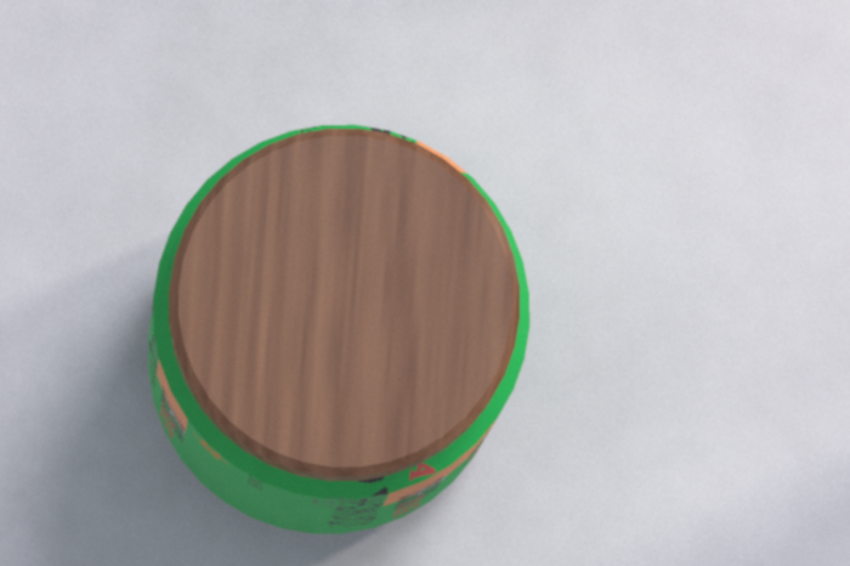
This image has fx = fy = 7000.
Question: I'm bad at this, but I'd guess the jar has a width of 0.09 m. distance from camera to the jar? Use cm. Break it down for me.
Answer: Actual size ~ 8.6 cm
Edge pixels: (170, 234), (494, 420)
Size in the image = sqrt((494 - 170)**2 + (420 - 234)**2) = 374 px
Distance = focal length * actual size / size in the image = 7000 * 8.6 / 374 = 161.0 cm
